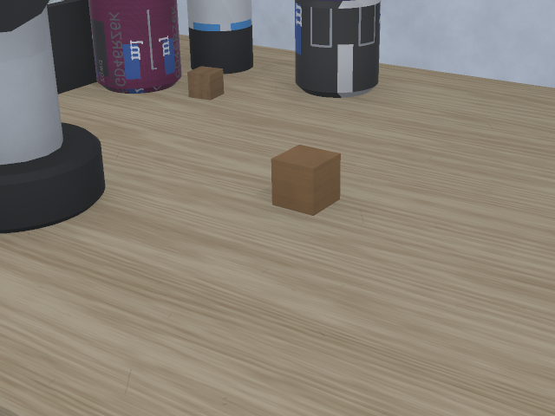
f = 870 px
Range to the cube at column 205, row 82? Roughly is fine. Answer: approx. 72 cm
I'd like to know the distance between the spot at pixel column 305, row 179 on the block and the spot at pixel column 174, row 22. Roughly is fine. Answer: approx. 30 cm
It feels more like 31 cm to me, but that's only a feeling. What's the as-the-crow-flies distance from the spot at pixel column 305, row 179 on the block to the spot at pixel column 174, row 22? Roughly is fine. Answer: approx. 30 cm
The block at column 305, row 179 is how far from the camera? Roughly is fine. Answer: approx. 50 cm
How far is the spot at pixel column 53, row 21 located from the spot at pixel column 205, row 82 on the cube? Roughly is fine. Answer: approx. 14 cm
